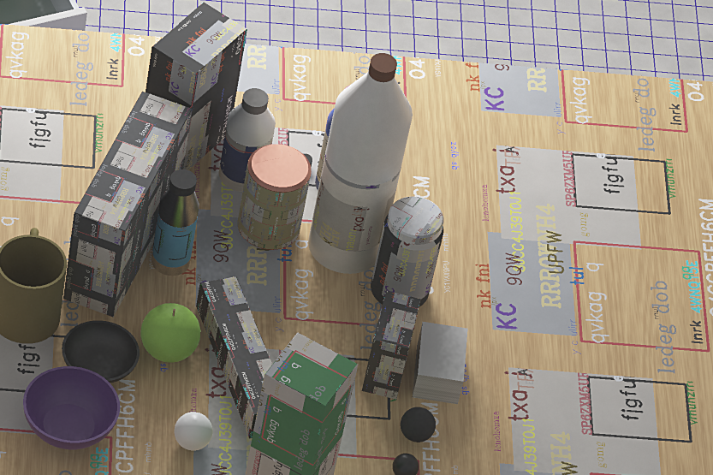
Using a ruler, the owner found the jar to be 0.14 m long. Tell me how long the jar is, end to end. 0.14 m
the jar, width 0.08 m
